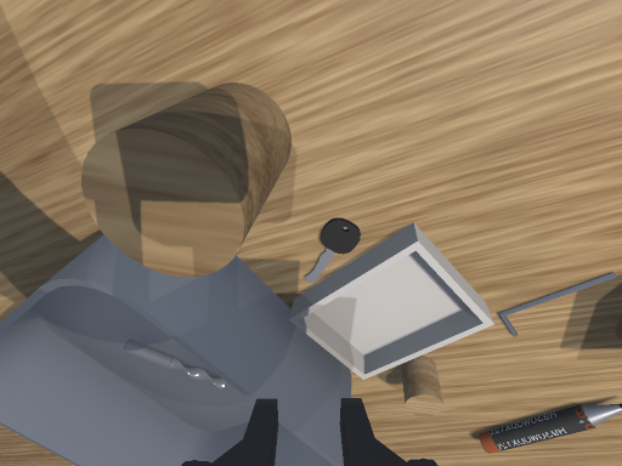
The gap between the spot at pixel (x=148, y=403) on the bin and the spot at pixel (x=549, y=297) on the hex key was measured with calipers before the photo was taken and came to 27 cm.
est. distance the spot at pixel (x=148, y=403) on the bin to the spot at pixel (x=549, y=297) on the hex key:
27 cm
